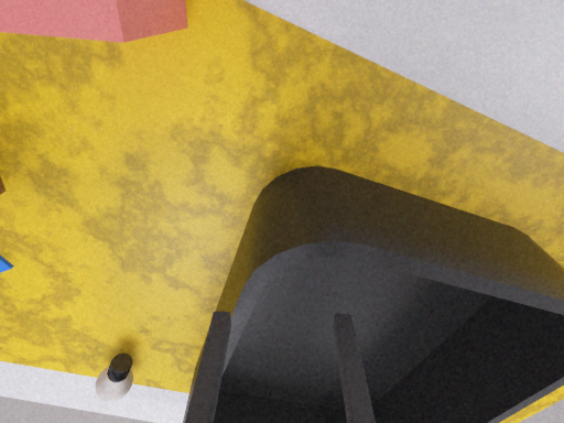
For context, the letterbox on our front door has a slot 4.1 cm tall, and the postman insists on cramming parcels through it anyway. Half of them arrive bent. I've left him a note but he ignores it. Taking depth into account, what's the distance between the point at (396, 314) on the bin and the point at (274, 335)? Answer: About 9.9 cm
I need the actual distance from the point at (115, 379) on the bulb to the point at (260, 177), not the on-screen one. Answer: About 21.8 cm
